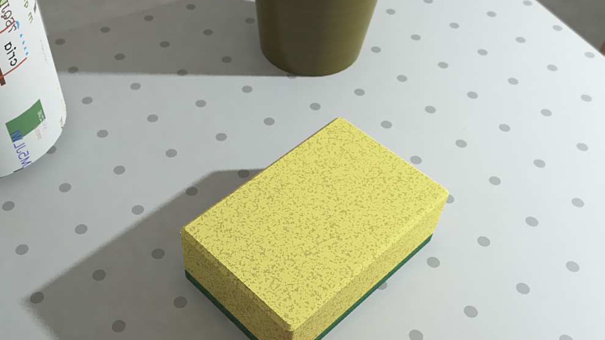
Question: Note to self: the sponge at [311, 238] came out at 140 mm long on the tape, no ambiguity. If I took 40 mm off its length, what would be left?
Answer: 100 mm

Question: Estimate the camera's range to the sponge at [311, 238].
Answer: About 363 mm

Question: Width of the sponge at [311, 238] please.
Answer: About 95 mm

